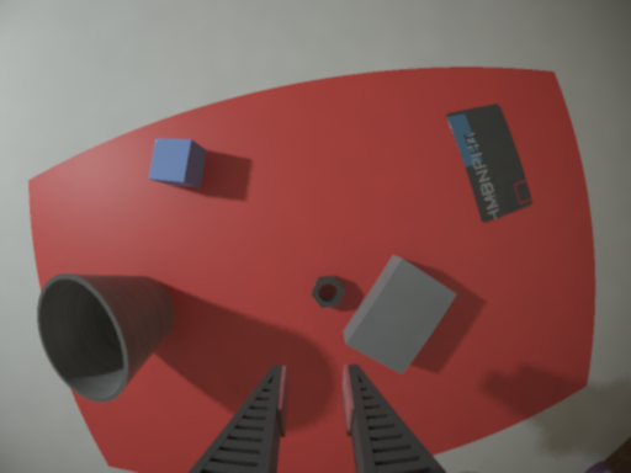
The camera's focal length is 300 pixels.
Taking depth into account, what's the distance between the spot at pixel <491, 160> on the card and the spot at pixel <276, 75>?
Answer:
173 mm
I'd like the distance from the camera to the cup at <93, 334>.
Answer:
170 mm
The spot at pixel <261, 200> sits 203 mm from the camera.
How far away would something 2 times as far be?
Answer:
406 mm
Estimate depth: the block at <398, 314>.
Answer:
179 mm
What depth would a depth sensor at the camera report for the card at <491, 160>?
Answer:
198 mm
